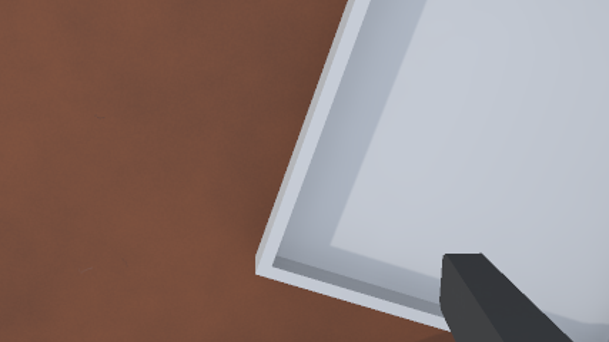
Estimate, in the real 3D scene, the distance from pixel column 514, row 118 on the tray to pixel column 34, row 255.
About 17.1 cm, straight-line.

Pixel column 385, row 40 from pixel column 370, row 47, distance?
0.5 cm or so.

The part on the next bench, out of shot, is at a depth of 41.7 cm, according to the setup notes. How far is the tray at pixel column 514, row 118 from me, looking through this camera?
The camera is 20.5 cm from the tray at pixel column 514, row 118.

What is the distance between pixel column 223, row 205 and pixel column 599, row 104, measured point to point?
Roughly 13 cm in a straight line.

